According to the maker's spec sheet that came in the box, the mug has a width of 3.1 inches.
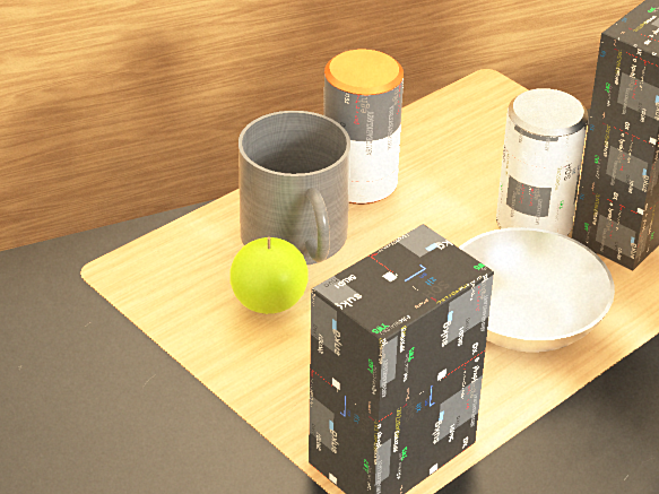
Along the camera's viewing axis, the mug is 43.9 inches out.
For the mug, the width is 3.1 inches.
